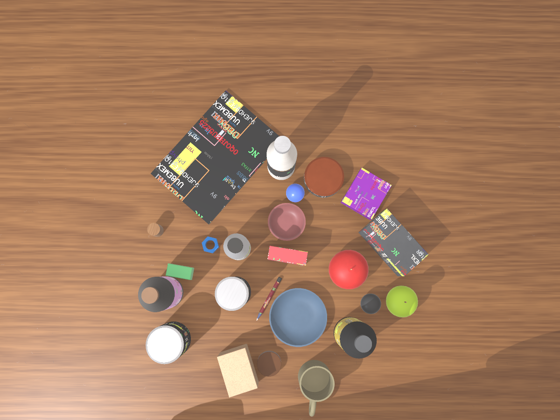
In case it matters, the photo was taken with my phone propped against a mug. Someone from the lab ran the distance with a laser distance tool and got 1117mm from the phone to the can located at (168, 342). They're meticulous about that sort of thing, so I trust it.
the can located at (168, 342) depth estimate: 1117mm
